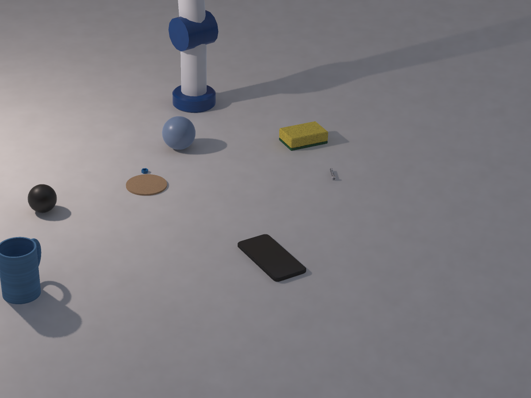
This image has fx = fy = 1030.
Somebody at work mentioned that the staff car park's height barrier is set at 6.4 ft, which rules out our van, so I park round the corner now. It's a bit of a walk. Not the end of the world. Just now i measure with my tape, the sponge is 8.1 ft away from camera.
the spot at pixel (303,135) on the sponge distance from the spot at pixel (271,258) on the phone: 1.7 ft
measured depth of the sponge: 8.1 ft
